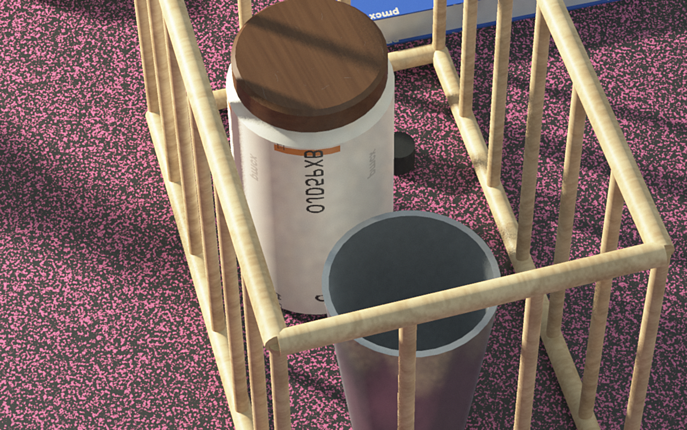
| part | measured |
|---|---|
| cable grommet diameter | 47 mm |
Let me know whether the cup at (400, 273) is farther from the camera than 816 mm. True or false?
True

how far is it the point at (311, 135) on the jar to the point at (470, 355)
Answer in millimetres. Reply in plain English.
Estimated: 117 mm.

